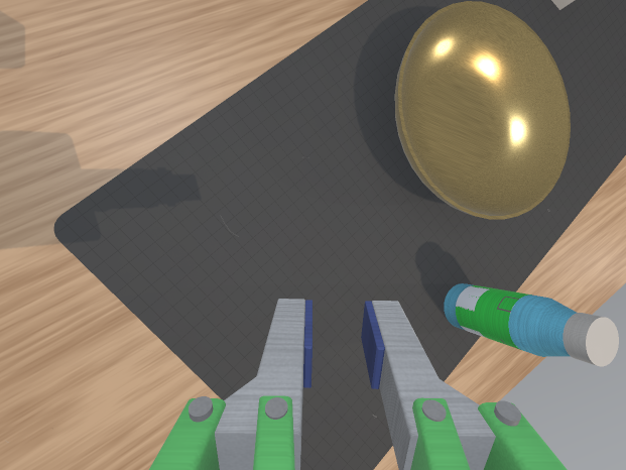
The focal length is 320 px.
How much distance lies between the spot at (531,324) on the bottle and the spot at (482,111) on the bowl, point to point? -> Roughly 0.206 m.
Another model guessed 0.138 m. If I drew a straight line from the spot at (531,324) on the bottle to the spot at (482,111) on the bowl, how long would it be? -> Roughly 0.206 m.
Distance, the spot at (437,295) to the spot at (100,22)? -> Roughly 0.341 m.
